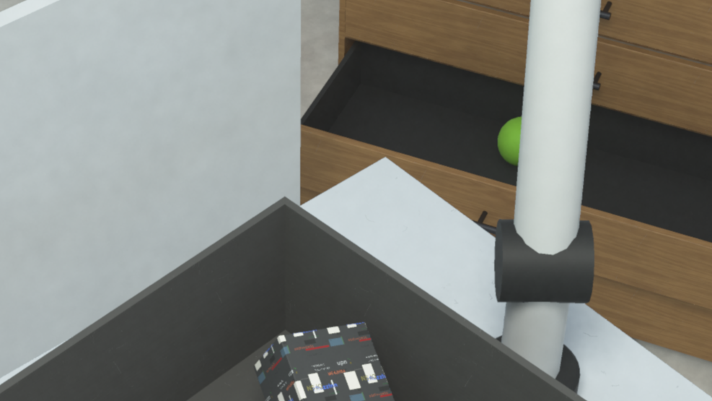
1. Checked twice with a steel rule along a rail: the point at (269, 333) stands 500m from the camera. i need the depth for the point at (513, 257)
1.54m
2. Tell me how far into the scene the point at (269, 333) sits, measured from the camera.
Roughly 1.72m. The 500m figure must have the wrong number or unit.
